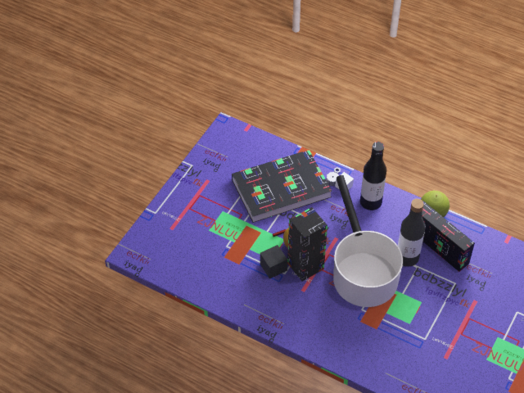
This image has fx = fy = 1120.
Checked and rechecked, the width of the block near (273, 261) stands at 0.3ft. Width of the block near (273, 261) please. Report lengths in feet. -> 0.3ft.
